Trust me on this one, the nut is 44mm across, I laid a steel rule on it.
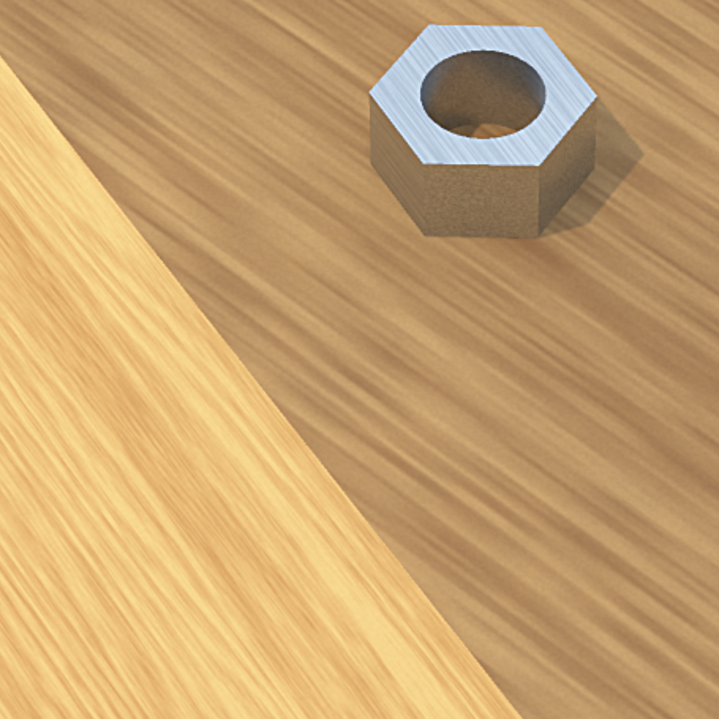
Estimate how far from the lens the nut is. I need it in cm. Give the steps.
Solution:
Actual size = 4.4 cm (as stated)
Endpoints: (370, 131), (594, 131)
Apparent size = 594 - 370 = 224 px
Focal length ~ 4180 px
Distance from the camera = focal length * actual size / apparent size = 4180 * 4.4 / 224 = 82.1 cm
